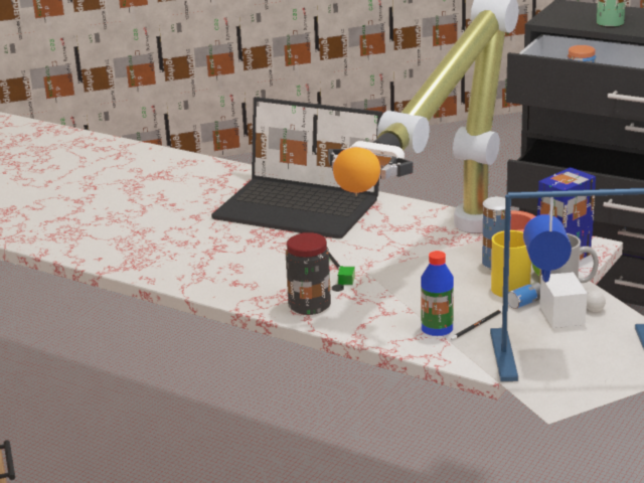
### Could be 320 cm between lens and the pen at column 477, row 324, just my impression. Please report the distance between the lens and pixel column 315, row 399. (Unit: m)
about 3.42 meters

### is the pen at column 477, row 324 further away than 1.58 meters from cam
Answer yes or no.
yes

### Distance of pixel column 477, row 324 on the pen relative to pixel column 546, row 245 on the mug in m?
about 0.25 meters

